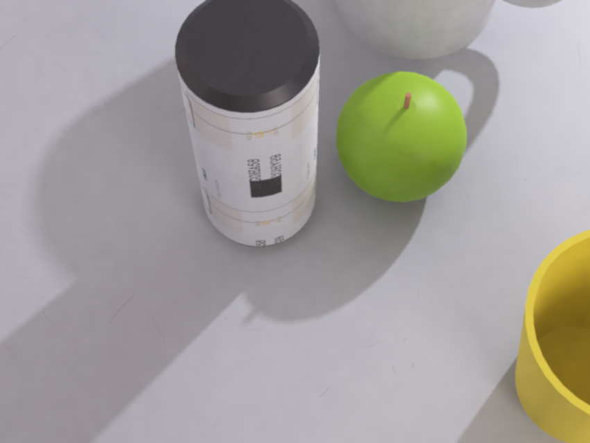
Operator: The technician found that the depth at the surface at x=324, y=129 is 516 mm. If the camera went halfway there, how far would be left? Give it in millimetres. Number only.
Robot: 258
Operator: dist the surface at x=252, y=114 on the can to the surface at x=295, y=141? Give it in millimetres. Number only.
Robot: 37
